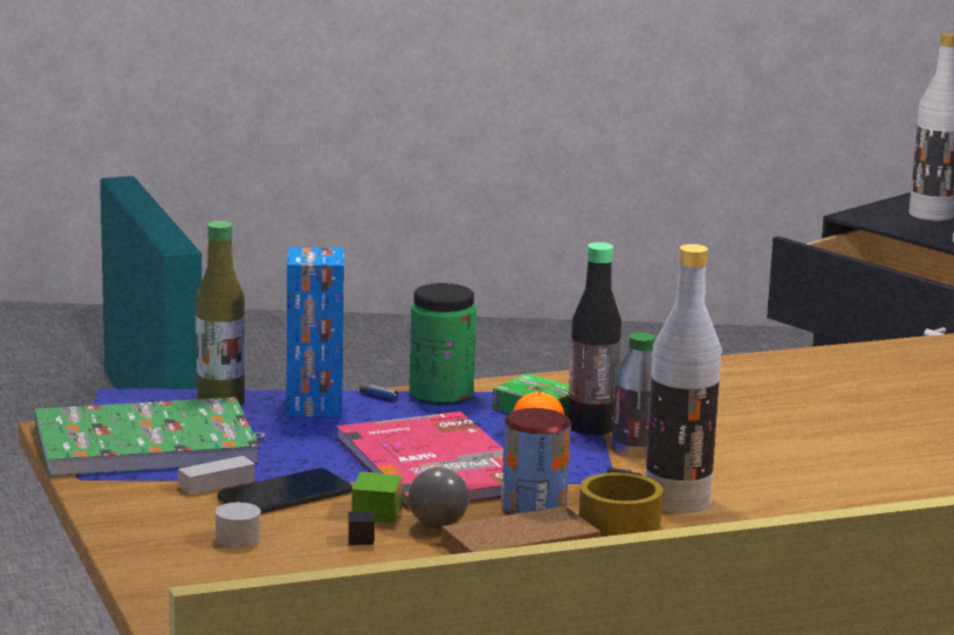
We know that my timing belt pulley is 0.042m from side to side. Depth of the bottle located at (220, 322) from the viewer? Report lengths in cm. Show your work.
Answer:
Physical size ≈ 5.7 cm
Edges: (197, 313), (244, 313)
Size in pixels = 244 − 197 = 47 px
Focal length ≈ 2530 px
Distance from the camera = focal length × physical size ÷ size in pixels = 2530 × 5.7 ÷ 47 = 306.8 cm
